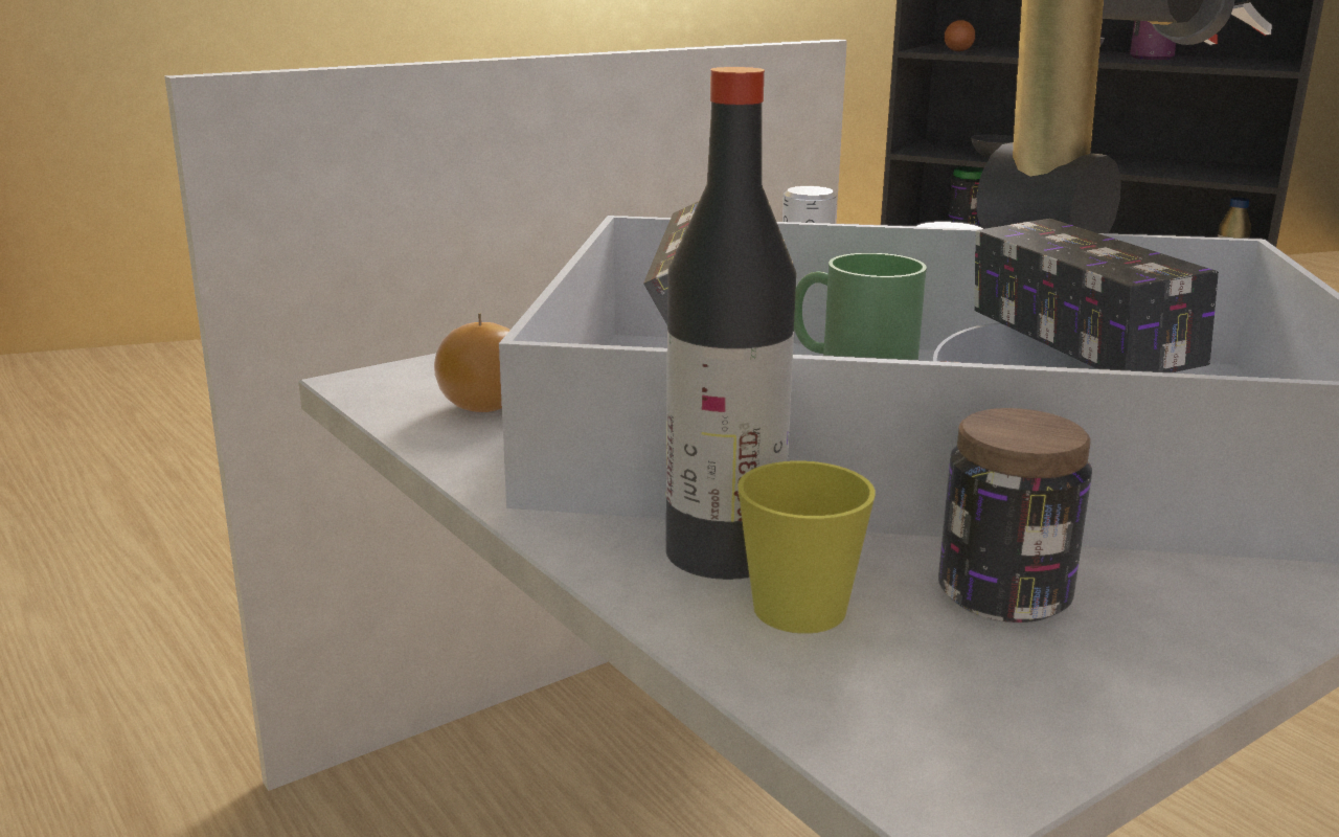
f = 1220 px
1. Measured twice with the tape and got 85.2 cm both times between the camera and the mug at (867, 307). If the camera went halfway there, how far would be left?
That would be 42.6 cm.
